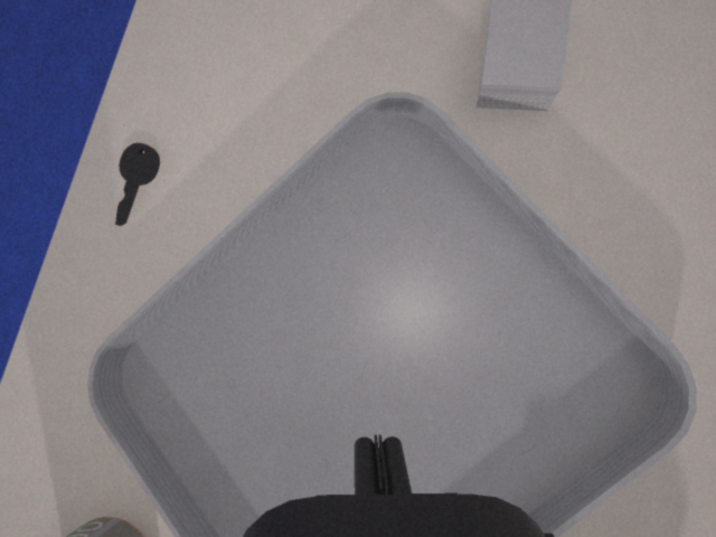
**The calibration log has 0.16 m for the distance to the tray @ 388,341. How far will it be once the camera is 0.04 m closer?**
That would be 0.12 m.

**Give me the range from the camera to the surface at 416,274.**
It's 0.16 m away.

